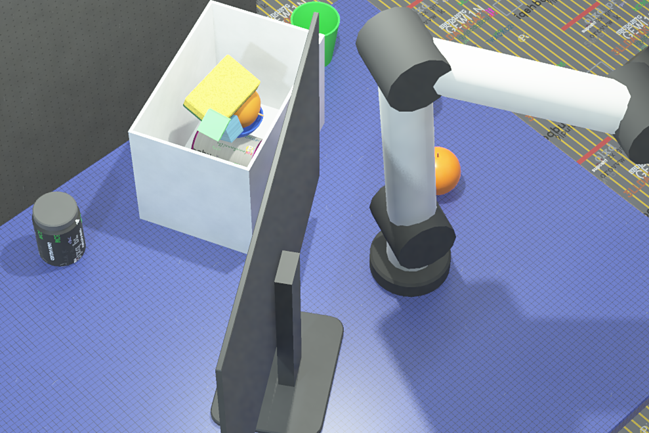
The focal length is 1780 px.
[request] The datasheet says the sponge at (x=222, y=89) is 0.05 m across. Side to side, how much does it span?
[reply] 0.05 m
